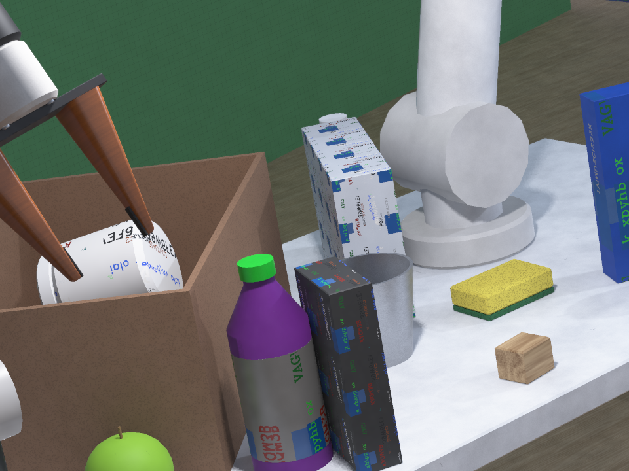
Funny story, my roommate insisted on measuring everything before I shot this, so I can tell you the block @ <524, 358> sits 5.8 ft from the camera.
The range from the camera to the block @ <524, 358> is 5.8 ft.
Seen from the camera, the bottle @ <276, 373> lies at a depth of 5.4 ft.
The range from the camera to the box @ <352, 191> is 6.3 ft.
